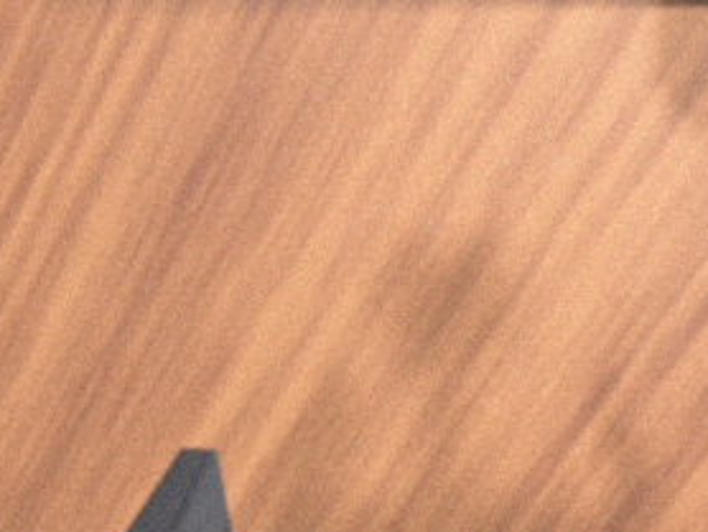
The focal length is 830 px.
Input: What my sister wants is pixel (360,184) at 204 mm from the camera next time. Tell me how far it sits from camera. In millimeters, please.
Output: 271 mm
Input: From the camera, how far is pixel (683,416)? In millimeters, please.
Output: 278 mm
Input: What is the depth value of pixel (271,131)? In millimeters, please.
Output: 271 mm
